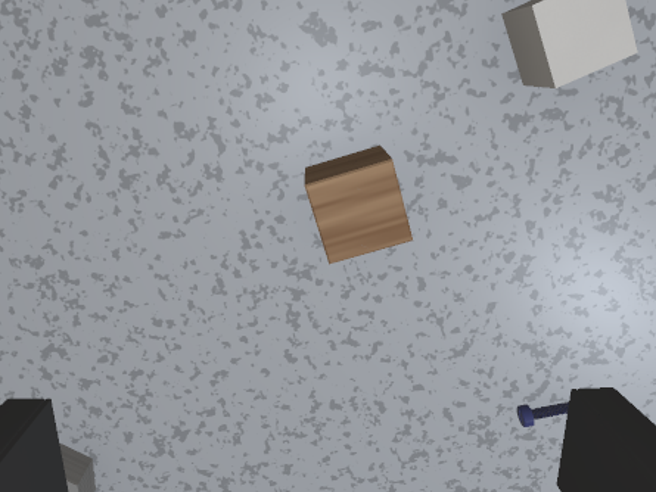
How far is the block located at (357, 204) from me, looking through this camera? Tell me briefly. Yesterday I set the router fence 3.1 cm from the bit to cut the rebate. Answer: It's about 20.9 cm away.
